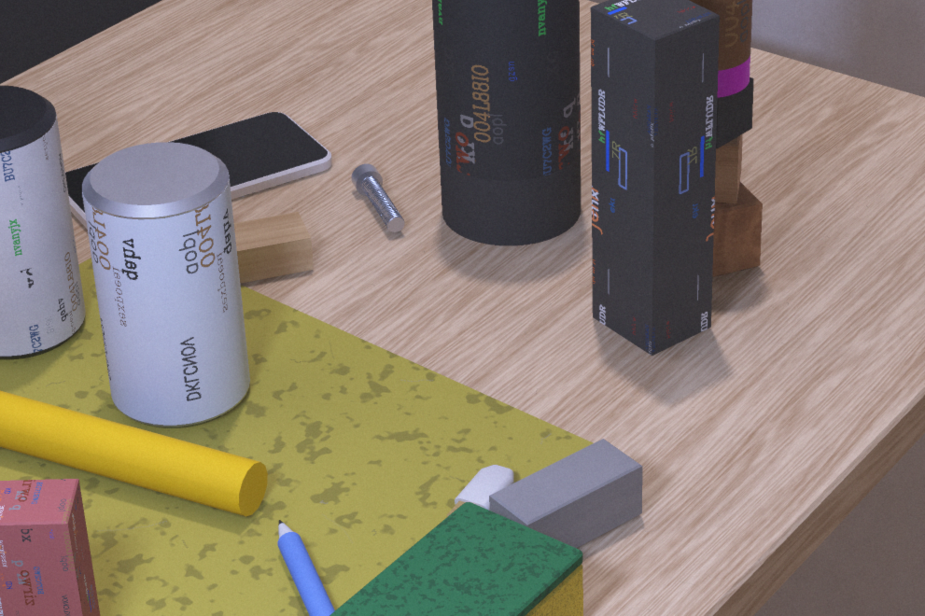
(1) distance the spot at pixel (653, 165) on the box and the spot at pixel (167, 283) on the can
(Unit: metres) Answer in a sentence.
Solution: That's roughly 0.23 m.
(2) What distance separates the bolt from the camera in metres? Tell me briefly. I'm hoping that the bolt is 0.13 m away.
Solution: Approximately 1.242 m.
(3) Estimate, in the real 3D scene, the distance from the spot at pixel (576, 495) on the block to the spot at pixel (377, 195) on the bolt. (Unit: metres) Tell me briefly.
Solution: About 0.309 m, straight-line.
